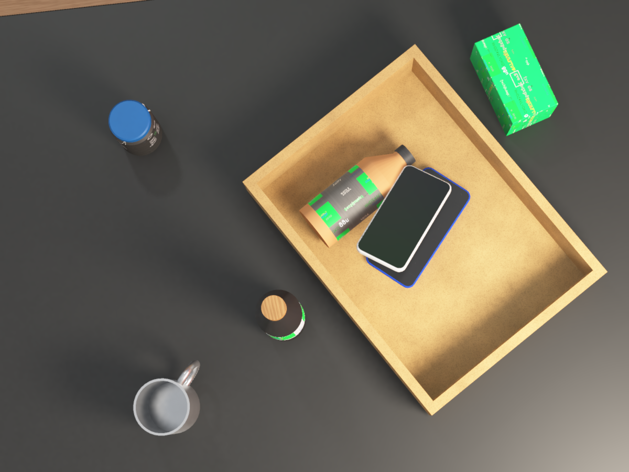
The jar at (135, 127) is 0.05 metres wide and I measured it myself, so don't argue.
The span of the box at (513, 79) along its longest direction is 0.11 metres.
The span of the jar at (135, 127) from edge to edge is 0.05 metres.
